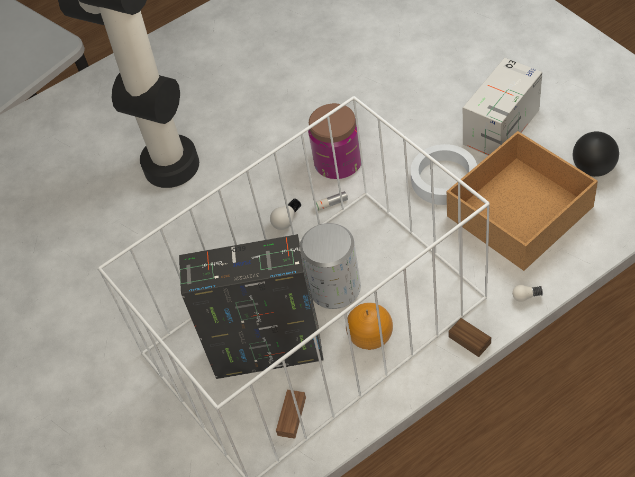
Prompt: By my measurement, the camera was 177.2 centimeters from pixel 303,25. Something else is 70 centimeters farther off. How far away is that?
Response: Going by the figure you gave, it's 247.2 centimeters.

